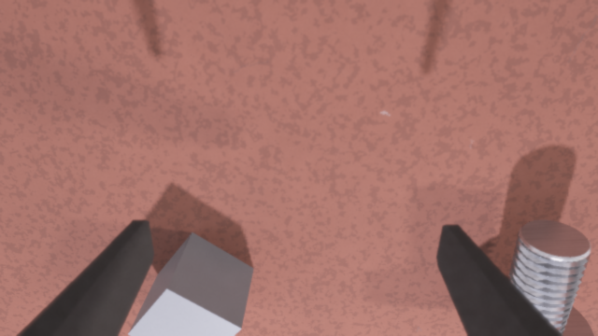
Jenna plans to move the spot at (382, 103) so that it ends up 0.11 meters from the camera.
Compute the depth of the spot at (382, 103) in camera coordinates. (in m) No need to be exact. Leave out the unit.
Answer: 0.12
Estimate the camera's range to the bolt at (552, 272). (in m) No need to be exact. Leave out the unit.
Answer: 0.12
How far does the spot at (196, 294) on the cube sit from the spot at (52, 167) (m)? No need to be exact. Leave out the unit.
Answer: 0.07
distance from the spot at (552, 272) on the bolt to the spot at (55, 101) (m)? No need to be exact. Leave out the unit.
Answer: 0.16
